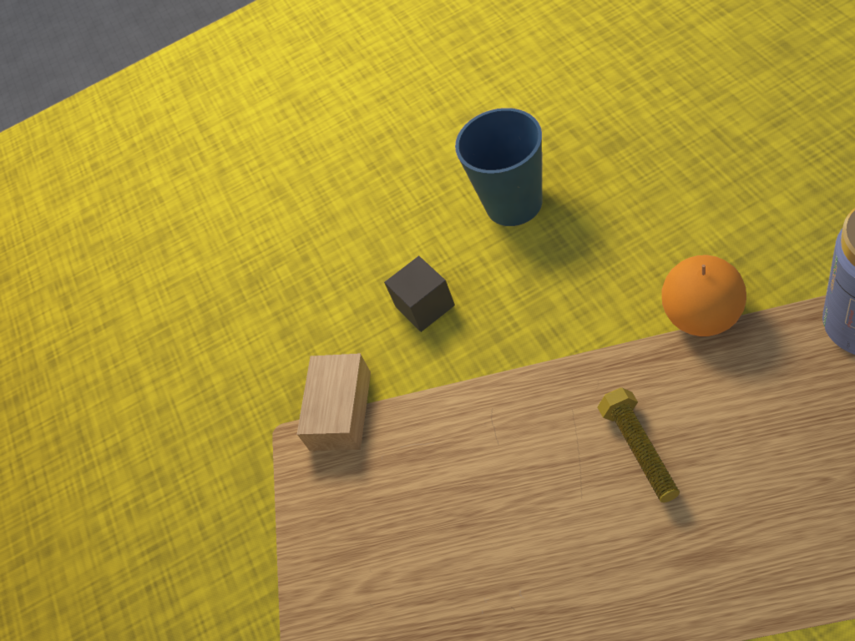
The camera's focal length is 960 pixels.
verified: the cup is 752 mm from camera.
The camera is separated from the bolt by 612 mm.
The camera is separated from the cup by 752 mm.
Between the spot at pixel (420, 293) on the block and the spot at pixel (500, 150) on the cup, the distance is 140 mm.
